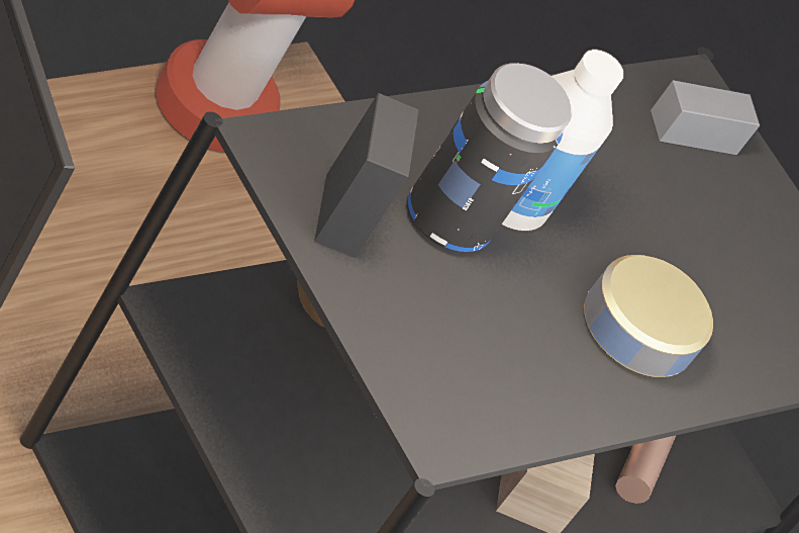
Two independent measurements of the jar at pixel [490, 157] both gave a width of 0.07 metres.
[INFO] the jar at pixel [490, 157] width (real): 0.07 metres.
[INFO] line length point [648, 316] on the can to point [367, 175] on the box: 0.25 metres.
